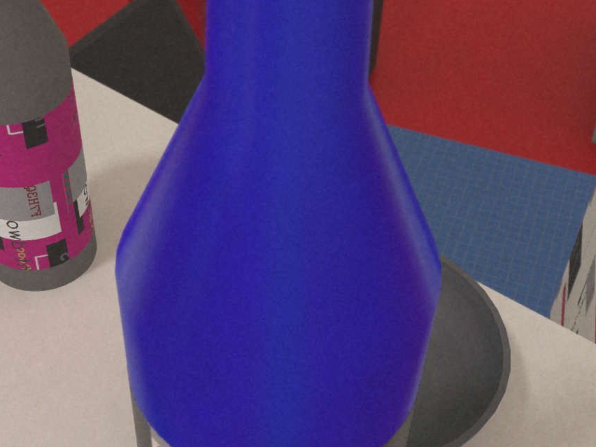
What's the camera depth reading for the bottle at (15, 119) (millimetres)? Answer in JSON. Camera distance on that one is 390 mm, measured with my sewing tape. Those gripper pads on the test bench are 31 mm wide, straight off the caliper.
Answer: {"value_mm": 390}
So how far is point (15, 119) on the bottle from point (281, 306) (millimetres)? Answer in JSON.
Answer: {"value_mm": 230}
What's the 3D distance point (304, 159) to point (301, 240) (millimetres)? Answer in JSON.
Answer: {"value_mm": 16}
